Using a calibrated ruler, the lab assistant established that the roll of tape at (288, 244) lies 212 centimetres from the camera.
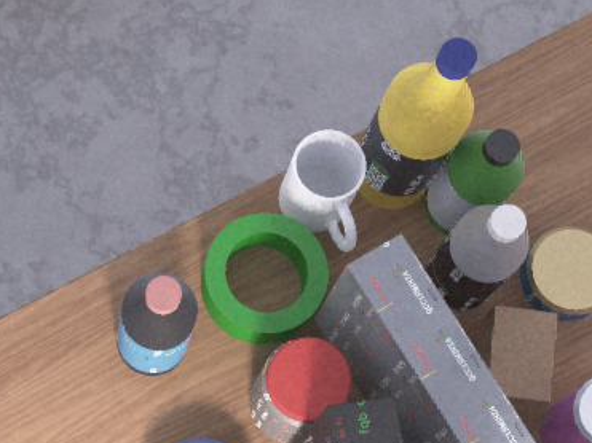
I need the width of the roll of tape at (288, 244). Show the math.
Distance from the camera = 212.0 cm (as stated)
Edge pixels: (205, 259), (322, 298)
Size in pixels = sqrt((322 - 205)^2 + (298 - 259)^2) = 123 px
Focal length ≈ 1850 px
Physical size = distance from the camera * size in pixels / focal length = 212.0 * 123 / 1850 = 14.1 cm
